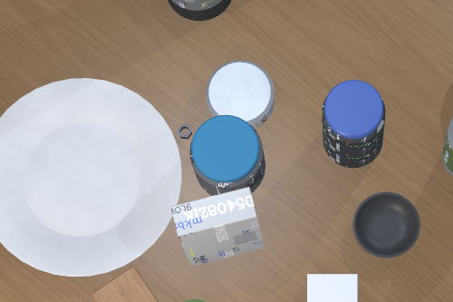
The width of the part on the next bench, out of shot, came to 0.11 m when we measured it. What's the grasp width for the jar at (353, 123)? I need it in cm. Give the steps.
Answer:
Depth ~ 195.7 cm
Opposite edges: (322, 123), (383, 123)
Apparent span = 383 - 322 = 61 px
Focal length ~ 1670 px
Actual span = depth * apparent span / focal length = 195.7 * 61 / 1670 = 7.1 cm
